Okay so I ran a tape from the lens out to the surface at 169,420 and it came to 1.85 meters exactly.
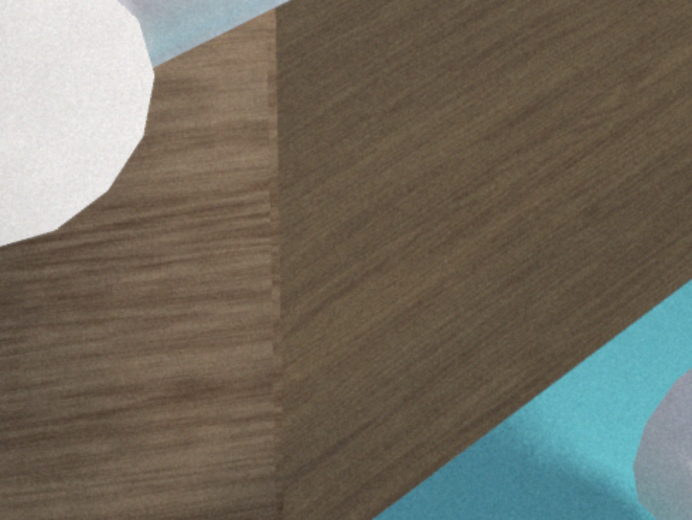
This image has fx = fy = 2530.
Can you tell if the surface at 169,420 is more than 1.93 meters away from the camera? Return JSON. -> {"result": false}
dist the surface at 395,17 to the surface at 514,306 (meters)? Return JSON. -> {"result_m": 0.57}
